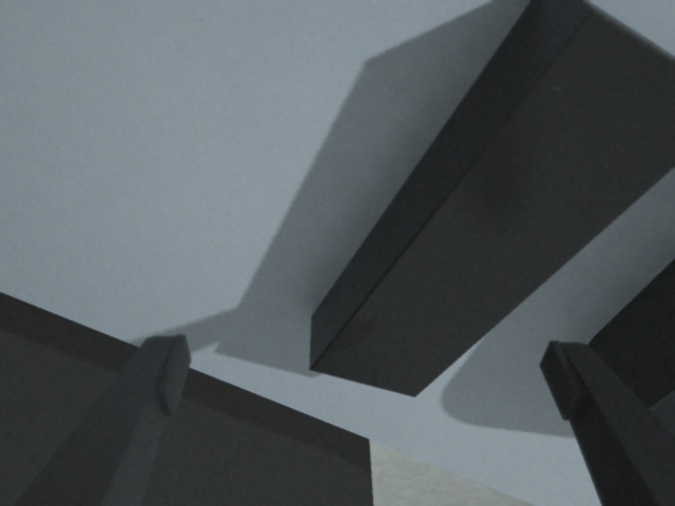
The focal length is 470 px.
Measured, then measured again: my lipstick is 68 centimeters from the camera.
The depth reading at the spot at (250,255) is 16.5 centimeters.
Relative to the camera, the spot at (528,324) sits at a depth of 19.3 centimeters.
